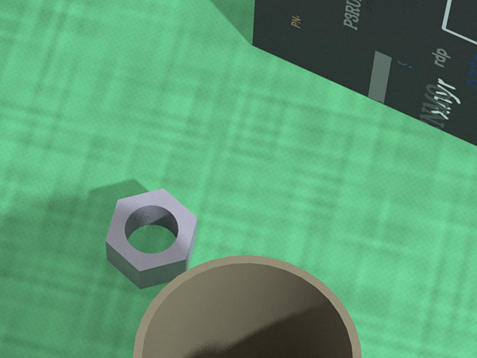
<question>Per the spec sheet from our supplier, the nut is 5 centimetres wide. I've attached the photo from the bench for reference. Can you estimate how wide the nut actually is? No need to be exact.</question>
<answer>Based on your figure, 5 centimetres.</answer>
